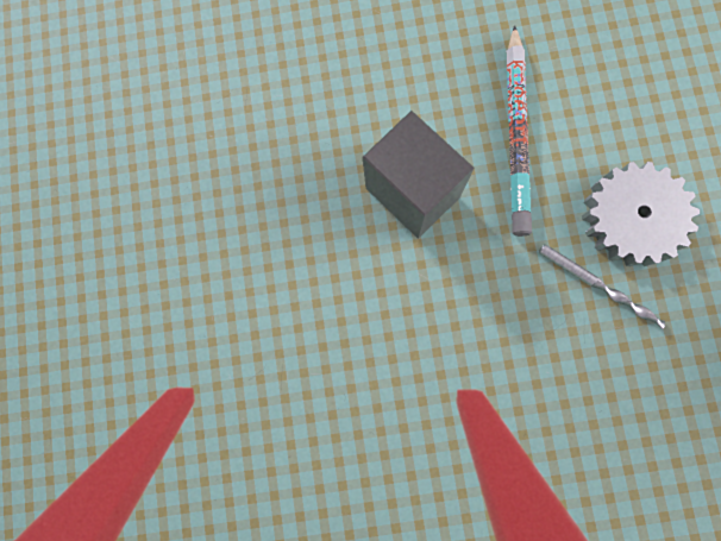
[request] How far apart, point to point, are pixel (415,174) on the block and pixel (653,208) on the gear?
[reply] around 0.13 meters
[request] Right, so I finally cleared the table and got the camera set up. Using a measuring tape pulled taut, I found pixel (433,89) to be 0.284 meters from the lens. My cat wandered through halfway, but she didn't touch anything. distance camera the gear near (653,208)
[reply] around 0.256 meters
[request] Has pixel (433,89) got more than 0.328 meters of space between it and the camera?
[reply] nope
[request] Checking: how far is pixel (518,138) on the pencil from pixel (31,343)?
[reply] around 0.282 meters
